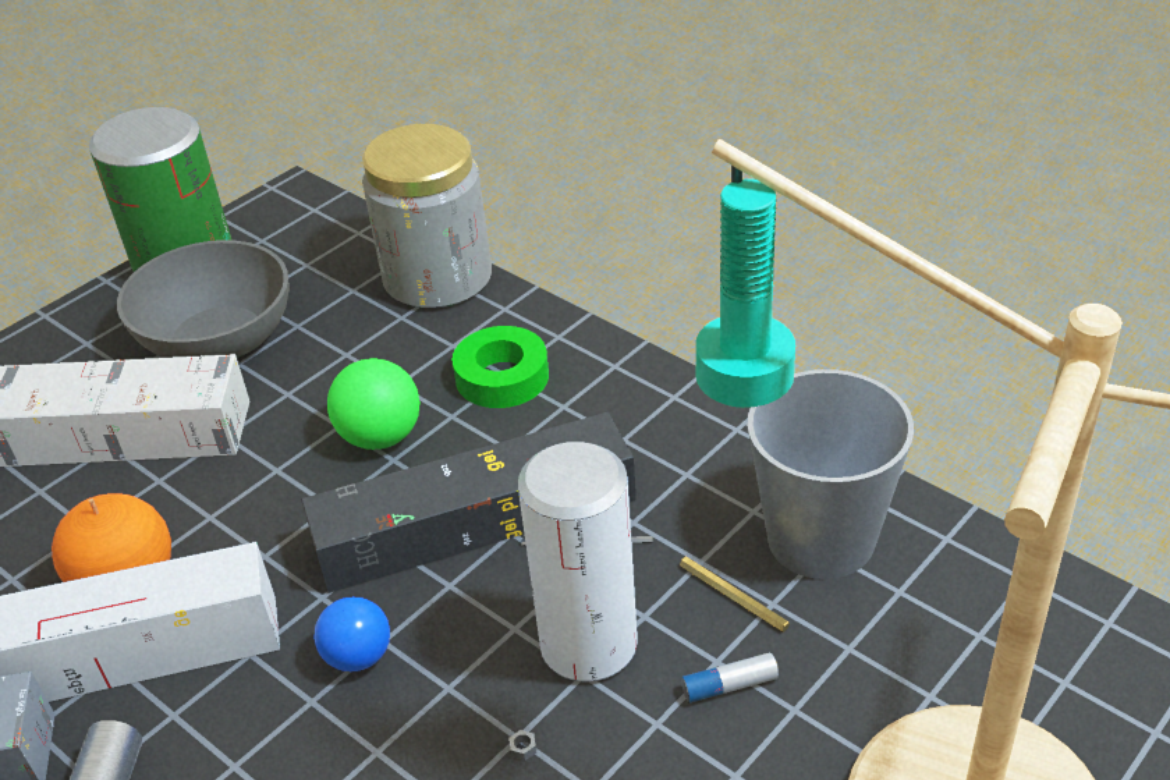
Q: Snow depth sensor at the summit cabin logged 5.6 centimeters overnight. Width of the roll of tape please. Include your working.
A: Distance ≈ 90.7 cm
Opposite edges: (453, 367), (548, 367)
Span in the image = 548 - 453 = 95 px
Focal length ≈ 1390 px
Real span = distance * span in the image / focal length = 90.7 * 95 / 1390 = 6.2 cm
